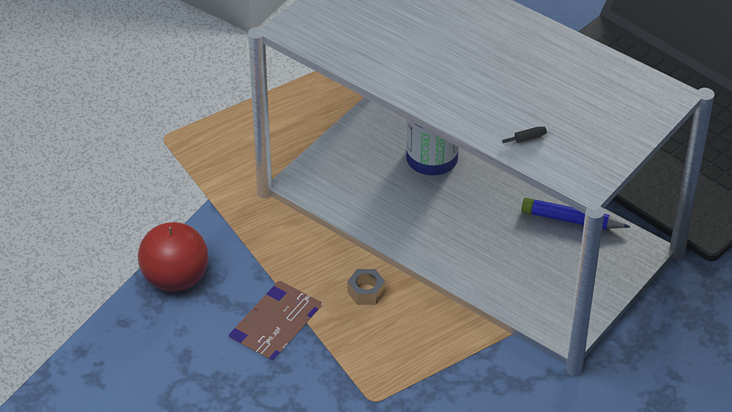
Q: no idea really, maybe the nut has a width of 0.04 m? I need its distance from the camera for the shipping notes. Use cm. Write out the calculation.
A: Physical size ≈ 3.6 cm
Edge pixels: (347, 287), (385, 287)
Apparent size = 385 - 347 = 38 px
Focal length ≈ 1920 px
Depth = focal length × physical size / apparent size = 1920 × 3.6 / 38 = 181.9 cm
